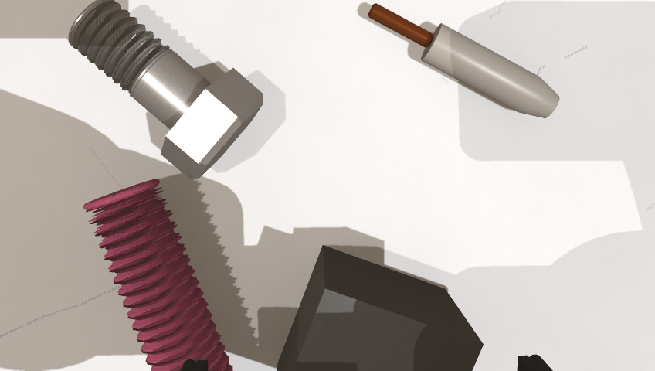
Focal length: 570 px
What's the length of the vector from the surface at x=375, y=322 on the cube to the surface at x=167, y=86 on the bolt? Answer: It comes to 2.9 inches.
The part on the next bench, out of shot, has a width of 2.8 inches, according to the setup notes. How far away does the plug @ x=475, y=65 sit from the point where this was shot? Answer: Looks like 5.7 inches.
